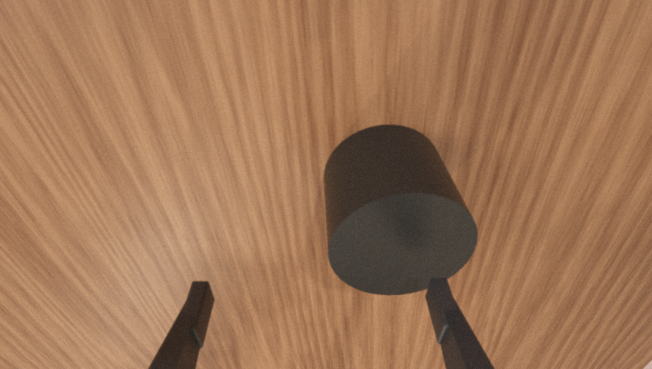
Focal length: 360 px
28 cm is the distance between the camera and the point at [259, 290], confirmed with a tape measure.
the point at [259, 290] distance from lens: 28 cm
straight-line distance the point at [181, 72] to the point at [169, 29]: 2 cm
